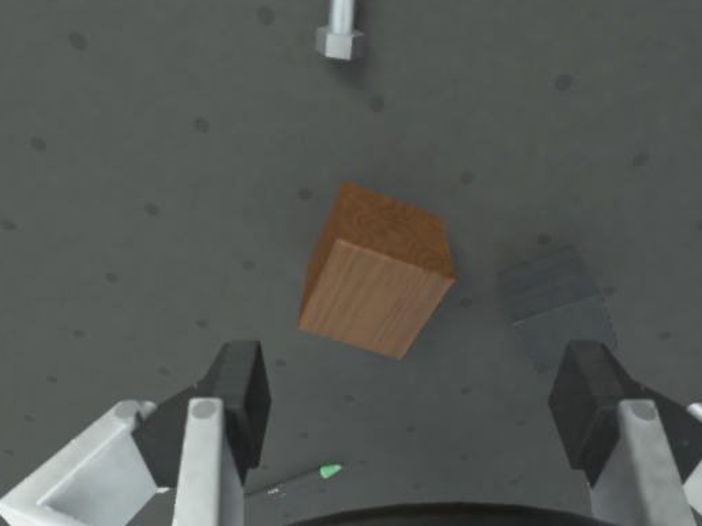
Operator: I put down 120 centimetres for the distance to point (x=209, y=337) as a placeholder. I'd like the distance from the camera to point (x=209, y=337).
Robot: 23.3 centimetres
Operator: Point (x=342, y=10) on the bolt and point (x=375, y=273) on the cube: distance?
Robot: 7.7 centimetres
